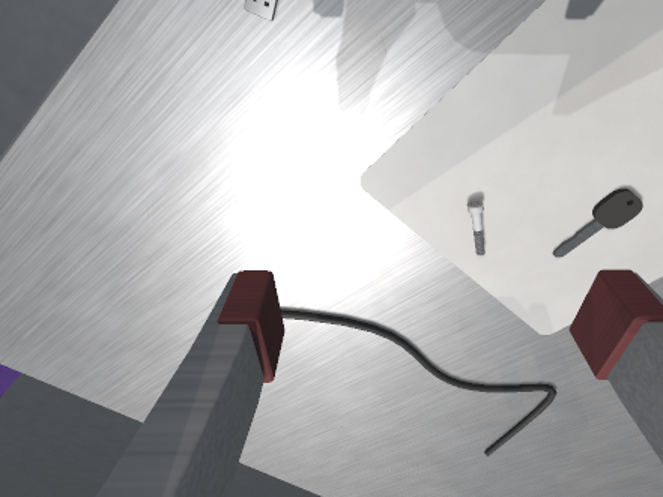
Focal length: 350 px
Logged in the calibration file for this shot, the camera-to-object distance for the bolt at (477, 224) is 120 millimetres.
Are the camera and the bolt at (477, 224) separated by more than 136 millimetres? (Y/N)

N

